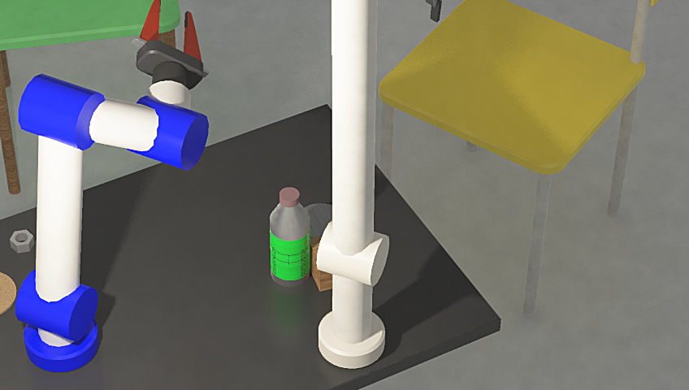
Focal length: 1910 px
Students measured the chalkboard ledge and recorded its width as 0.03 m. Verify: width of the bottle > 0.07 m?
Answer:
no
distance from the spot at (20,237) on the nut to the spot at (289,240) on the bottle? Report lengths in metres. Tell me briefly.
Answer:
Around 0.45 m.
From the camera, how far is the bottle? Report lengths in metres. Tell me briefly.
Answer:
Roughly 2.87 m from the viewpoint.
